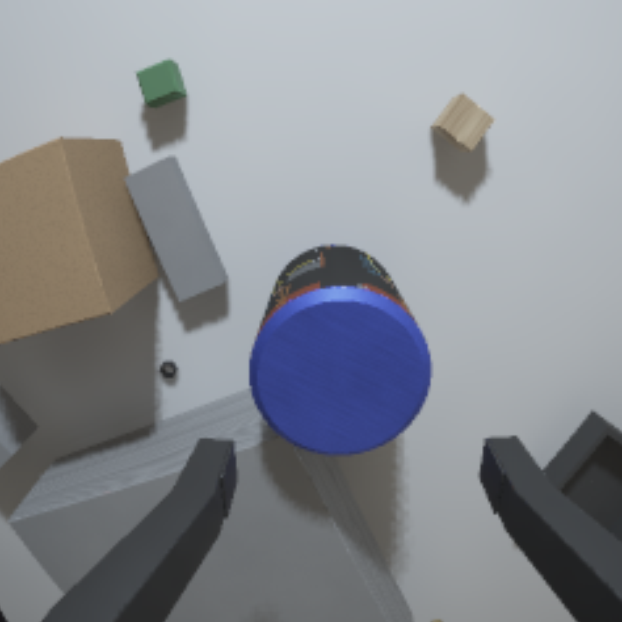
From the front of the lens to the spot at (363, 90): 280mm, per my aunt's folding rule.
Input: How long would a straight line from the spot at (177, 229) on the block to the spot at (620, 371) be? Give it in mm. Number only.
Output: 301
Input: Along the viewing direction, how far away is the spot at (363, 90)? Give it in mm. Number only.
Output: 280
